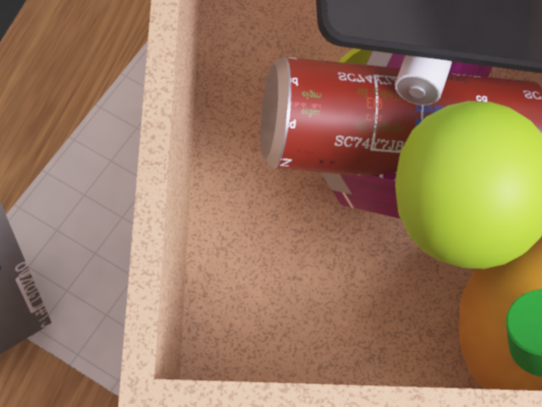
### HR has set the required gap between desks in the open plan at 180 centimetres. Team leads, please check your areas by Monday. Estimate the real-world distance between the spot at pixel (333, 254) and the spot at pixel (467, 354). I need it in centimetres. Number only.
9.6

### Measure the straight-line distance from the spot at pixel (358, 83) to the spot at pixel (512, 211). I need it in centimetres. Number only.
10

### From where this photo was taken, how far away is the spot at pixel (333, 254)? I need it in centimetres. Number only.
54.5

